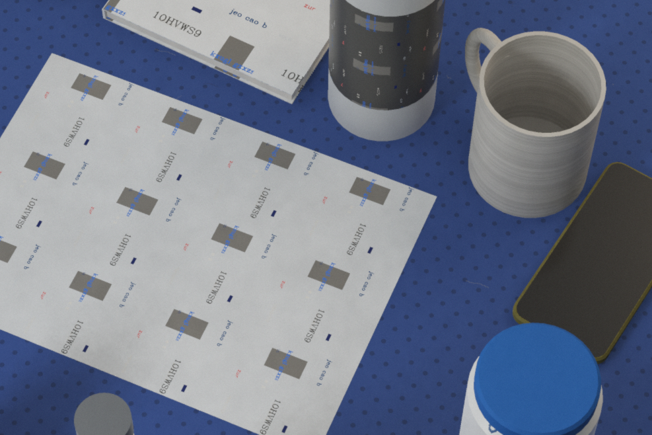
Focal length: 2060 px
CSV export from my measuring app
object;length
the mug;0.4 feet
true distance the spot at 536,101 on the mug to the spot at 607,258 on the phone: 0.4 feet.
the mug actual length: 0.4 feet.
